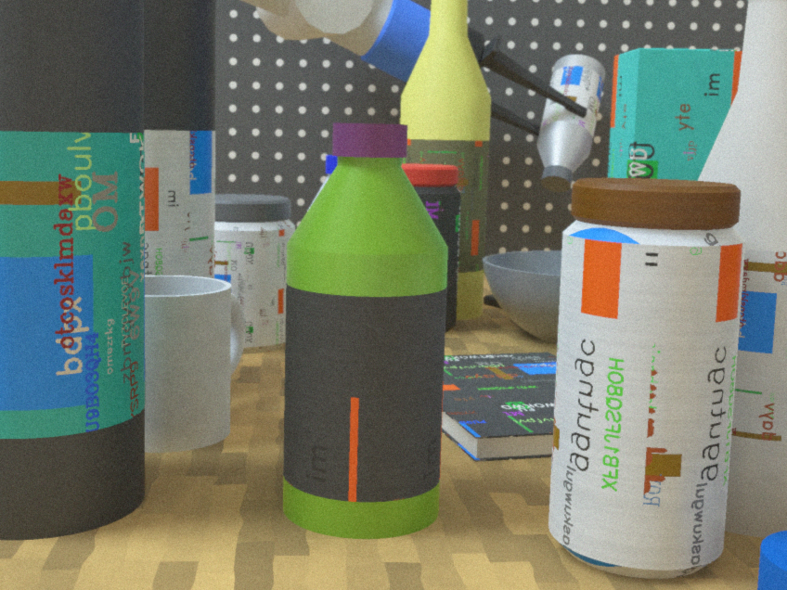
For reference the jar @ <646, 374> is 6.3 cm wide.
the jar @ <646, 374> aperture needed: 6.3 cm.
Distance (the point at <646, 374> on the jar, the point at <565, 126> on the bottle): 71.9 cm.
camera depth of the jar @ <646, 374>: 35.9 cm.
